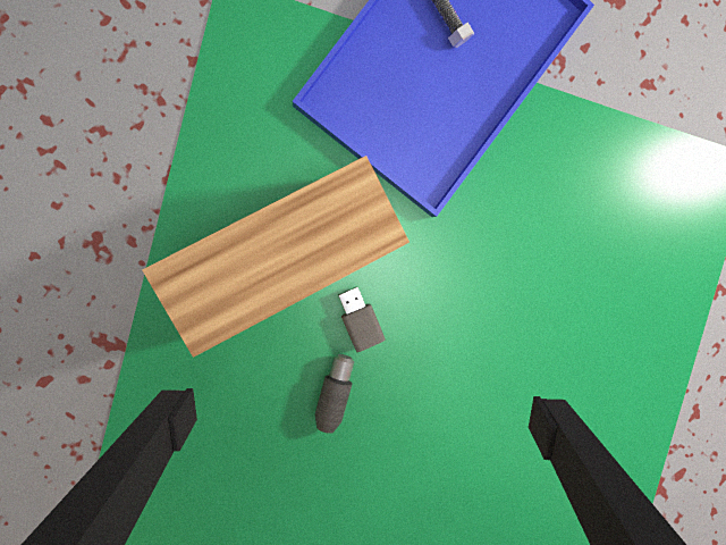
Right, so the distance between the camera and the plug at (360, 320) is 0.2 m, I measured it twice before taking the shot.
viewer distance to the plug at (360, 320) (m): 0.2
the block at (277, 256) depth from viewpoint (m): 0.154
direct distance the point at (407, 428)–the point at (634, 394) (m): 0.117
